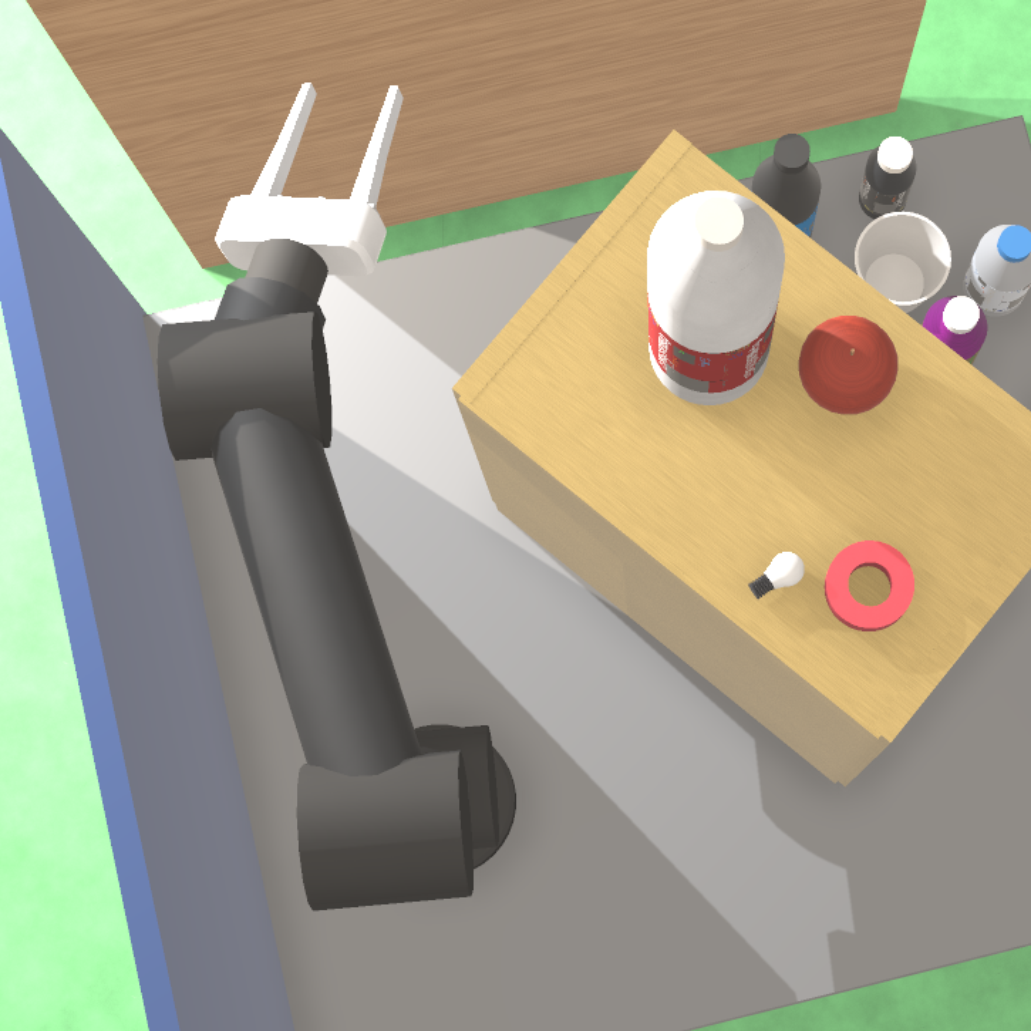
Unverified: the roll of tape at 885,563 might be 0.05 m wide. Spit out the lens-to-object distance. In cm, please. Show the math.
True size ≈ 6.3 cm
Edge pixels: (825, 585), (913, 585)
Size in the image = 913 - 825 = 88 px
Focal length ≈ 2470 px
Depth = focal length · true size / size in the image = 2470 · 6.3 / 88 = 176.8 cm
